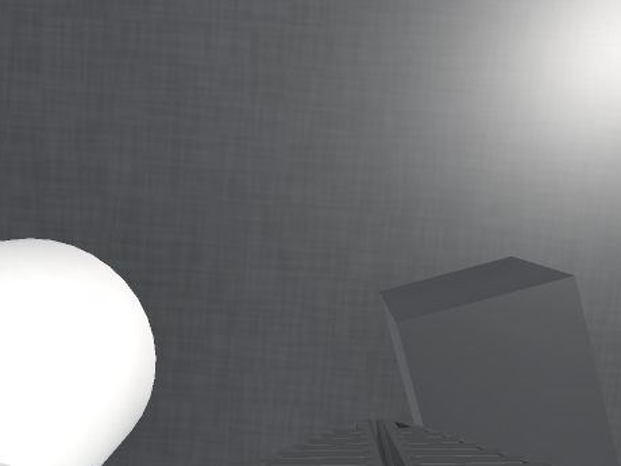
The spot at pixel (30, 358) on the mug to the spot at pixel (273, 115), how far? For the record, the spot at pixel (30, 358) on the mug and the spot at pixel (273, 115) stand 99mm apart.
99mm

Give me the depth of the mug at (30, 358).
roughly 117mm

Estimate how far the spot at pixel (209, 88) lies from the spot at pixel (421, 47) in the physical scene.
roughly 67mm

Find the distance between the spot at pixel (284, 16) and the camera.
roughly 177mm

